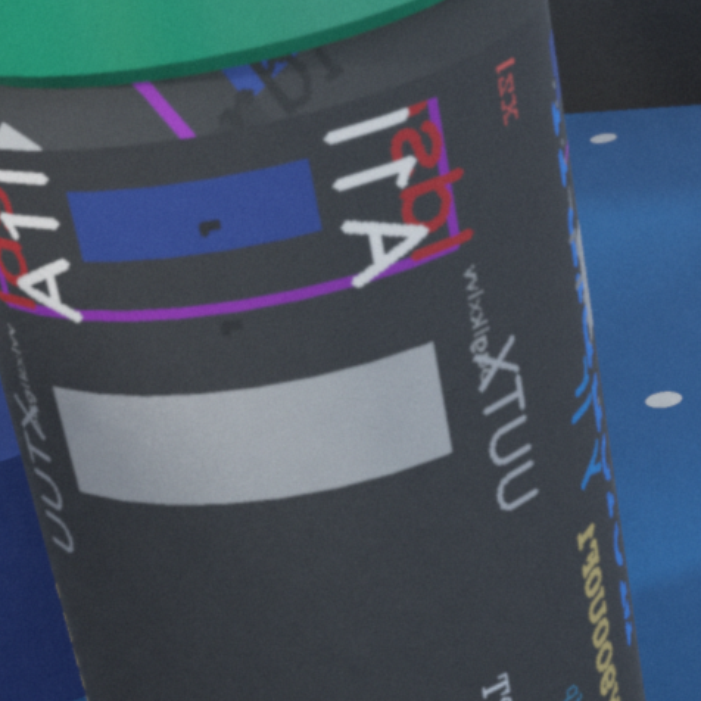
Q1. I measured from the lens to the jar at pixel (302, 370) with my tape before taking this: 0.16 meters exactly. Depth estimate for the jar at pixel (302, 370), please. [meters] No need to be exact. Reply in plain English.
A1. The jar at pixel (302, 370) has a depth from the camera of 0.16 meters.

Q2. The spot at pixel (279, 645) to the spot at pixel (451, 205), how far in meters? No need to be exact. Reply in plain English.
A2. Taking depth into account, the spot at pixel (279, 645) and the spot at pixel (451, 205) are 0.04 meters apart.

